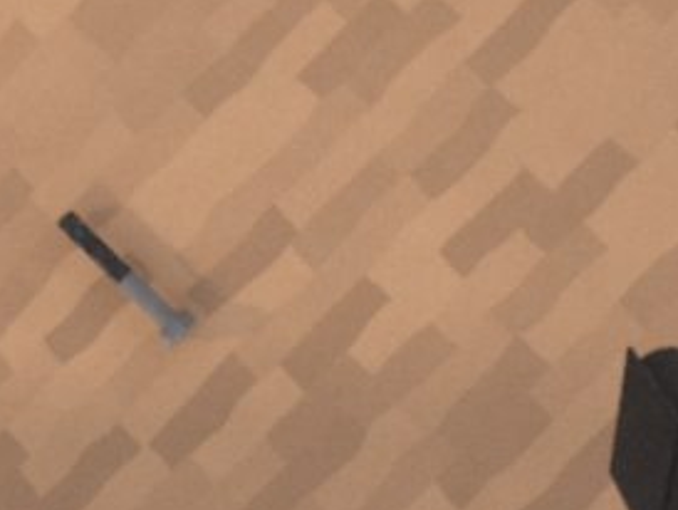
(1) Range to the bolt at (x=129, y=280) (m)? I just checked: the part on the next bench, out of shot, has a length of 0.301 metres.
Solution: Depth: 0.179 metres.
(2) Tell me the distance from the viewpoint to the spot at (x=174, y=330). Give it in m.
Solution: The camera is 0.176 metres from the spot at (x=174, y=330).
